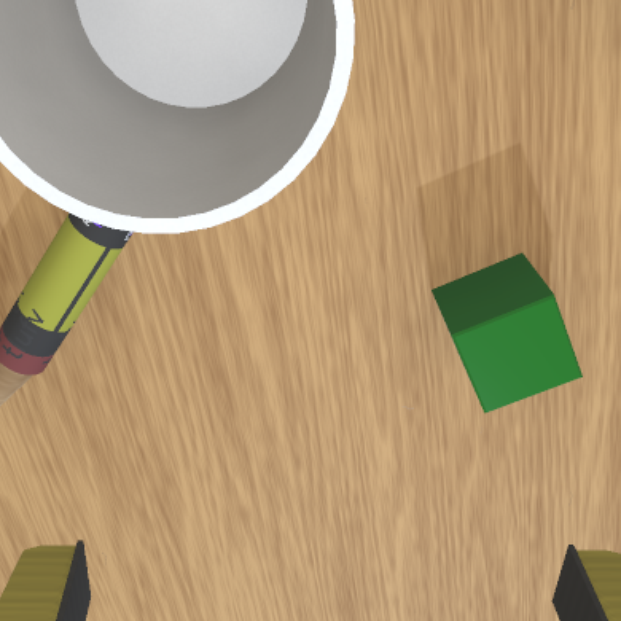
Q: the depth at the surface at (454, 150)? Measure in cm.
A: approximately 23.1 centimetres
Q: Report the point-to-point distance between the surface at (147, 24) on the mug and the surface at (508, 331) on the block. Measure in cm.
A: approximately 13.4 centimetres
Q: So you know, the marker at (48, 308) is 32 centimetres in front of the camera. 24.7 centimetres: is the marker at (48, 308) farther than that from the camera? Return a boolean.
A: true
